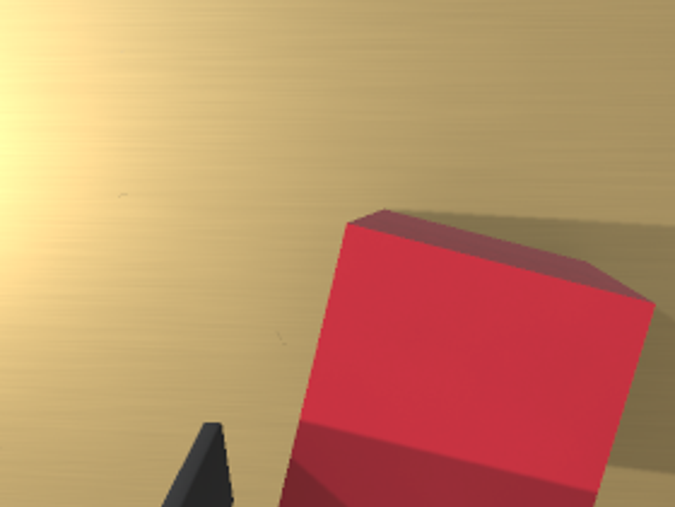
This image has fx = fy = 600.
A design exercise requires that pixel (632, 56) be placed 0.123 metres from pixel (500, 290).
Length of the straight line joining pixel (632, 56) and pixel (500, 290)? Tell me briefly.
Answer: Approximately 0.091 metres.
